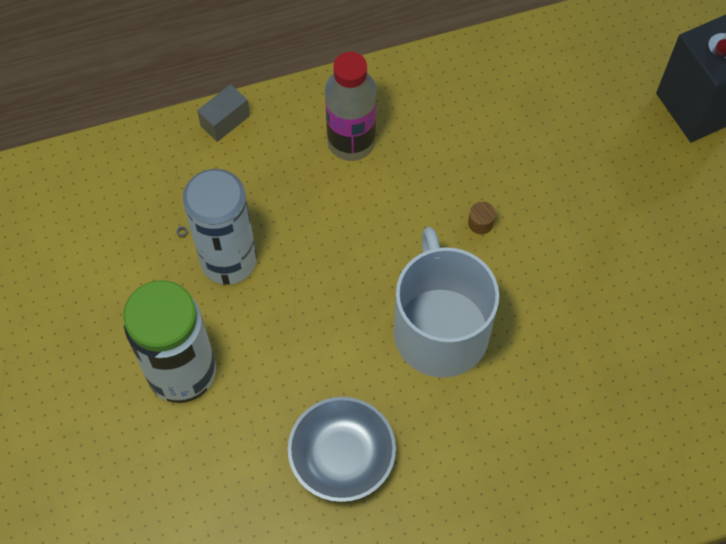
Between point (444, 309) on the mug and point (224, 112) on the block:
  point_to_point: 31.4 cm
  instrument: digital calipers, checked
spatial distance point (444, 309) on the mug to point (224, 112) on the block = 31.4 cm
